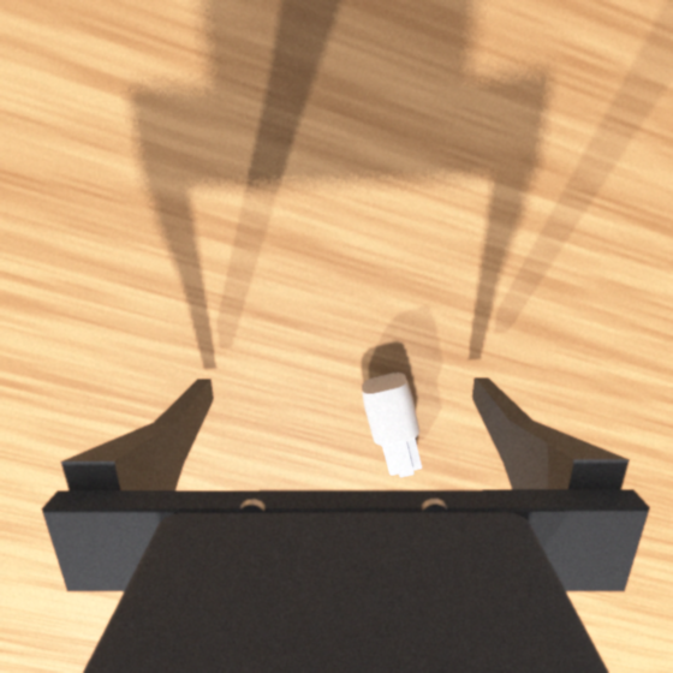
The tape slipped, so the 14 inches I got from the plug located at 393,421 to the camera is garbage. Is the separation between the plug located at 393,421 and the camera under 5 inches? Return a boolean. false
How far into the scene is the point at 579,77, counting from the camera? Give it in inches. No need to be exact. 5 inches
